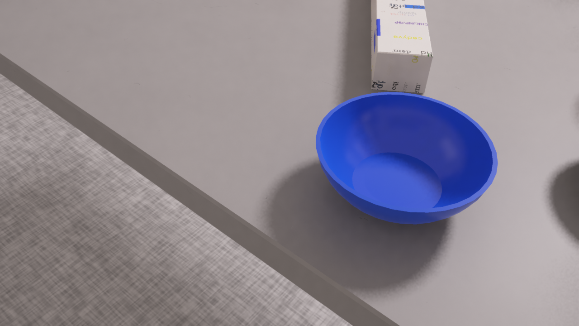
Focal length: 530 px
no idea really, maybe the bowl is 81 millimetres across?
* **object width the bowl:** 113 millimetres.
